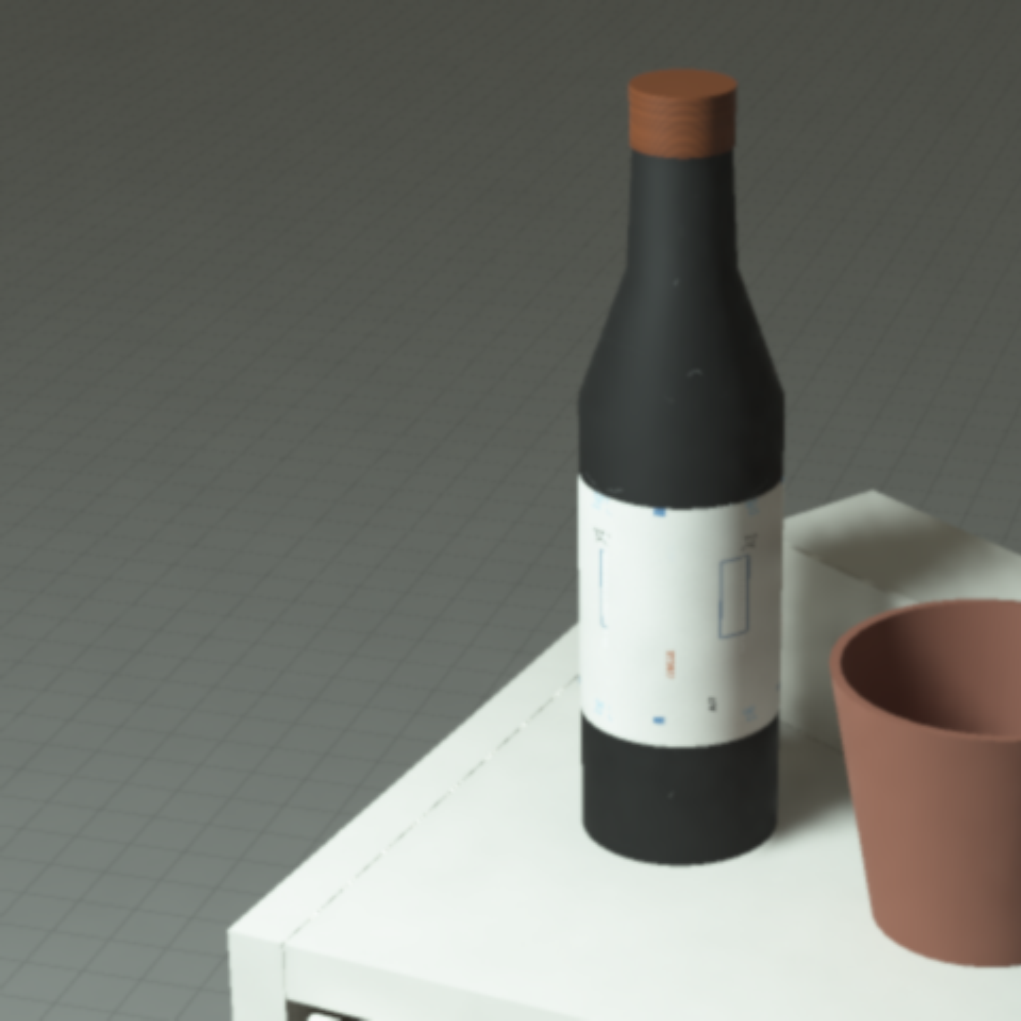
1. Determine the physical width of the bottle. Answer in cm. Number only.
5.9
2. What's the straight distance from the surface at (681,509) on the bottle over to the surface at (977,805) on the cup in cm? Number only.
12
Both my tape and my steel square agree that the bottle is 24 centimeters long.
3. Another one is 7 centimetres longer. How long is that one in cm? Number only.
31
